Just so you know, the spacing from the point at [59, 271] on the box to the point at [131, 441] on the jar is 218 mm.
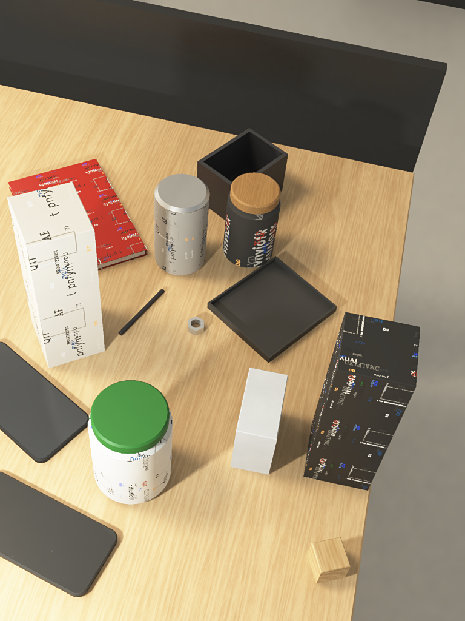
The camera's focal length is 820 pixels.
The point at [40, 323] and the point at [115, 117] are 522 mm apart.
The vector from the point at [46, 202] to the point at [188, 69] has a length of 621 mm.
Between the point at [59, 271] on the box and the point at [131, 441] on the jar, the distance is 218 mm.
